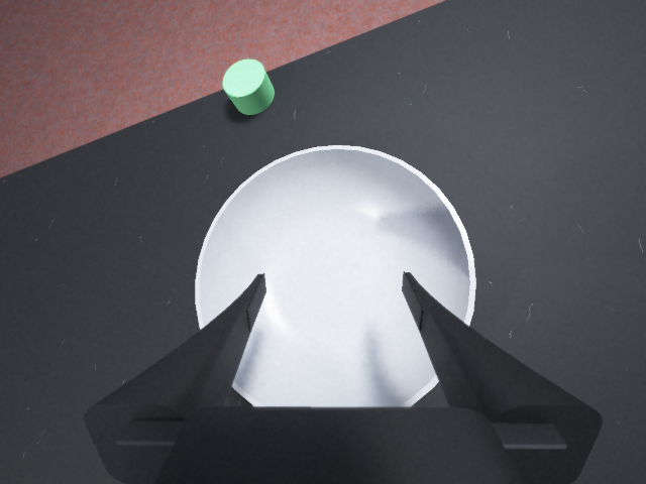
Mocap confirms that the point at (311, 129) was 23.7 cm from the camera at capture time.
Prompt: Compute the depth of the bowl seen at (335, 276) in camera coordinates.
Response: It's 19.8 cm away.

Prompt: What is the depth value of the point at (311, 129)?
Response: No need to estimate: it's 23.7 cm.

